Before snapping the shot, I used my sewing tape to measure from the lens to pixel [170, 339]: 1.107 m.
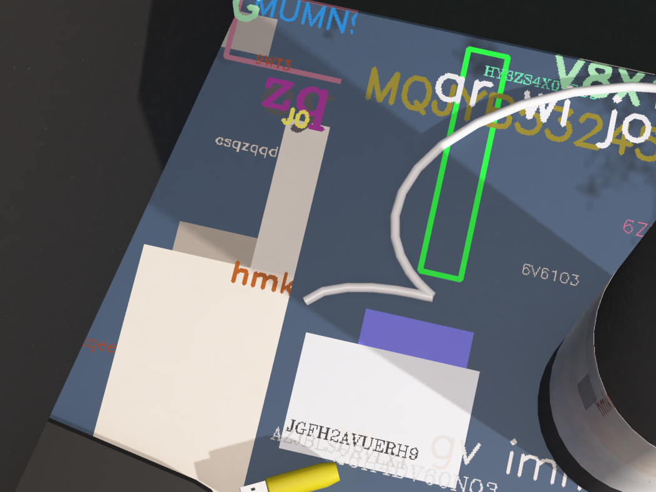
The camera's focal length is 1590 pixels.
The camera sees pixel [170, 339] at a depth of 1.107 m.
